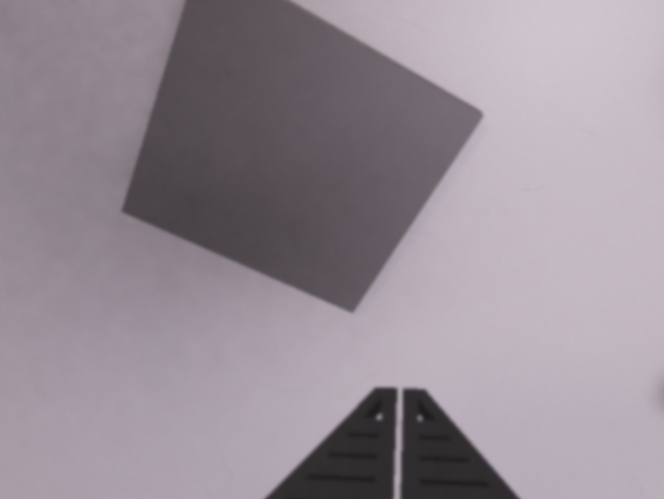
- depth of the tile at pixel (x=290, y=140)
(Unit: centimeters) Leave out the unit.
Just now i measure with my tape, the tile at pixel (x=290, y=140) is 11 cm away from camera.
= 11
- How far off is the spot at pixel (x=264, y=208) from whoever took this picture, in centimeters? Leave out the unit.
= 12.2
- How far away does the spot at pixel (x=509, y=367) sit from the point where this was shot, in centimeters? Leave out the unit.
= 14.6
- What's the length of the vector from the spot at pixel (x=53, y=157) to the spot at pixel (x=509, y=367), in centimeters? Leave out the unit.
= 14.4
